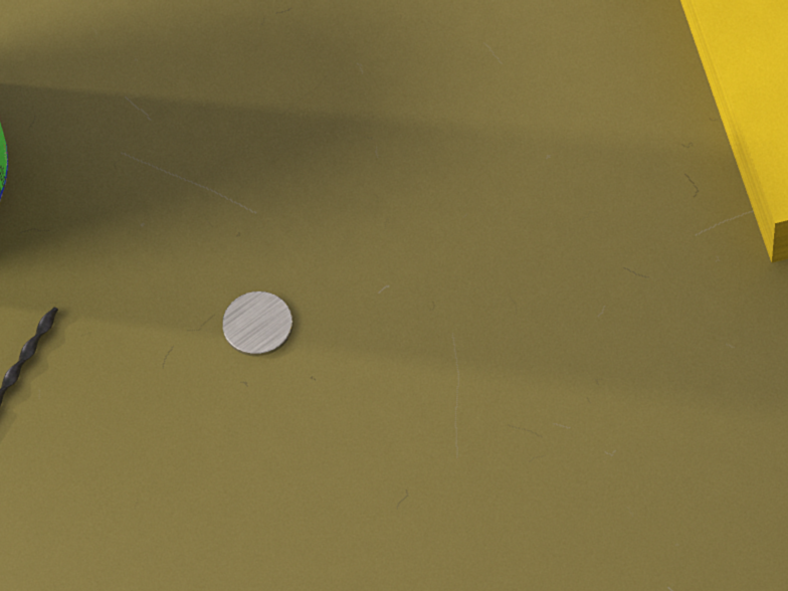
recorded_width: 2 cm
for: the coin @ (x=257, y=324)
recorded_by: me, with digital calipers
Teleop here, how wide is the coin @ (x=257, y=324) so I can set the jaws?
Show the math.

Actual size = 2.0 cm (your figure)
Answer: 2.0 cm
